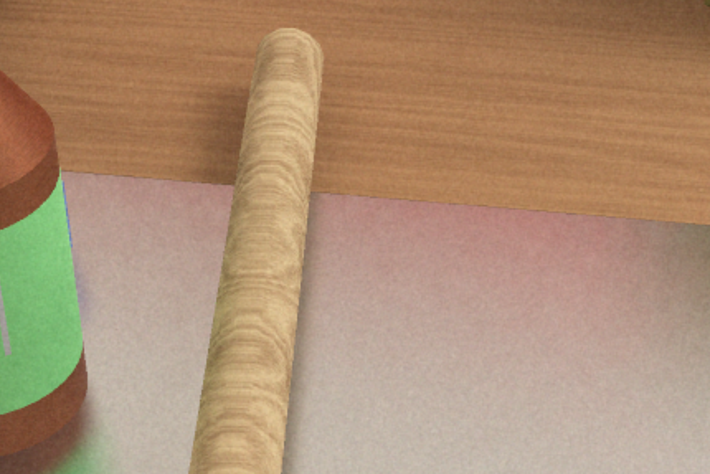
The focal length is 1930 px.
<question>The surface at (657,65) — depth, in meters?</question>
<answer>0.715</answer>
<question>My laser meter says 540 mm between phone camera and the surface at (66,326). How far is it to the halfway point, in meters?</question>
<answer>0.27</answer>
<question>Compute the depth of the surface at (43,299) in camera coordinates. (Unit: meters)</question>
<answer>0.525</answer>
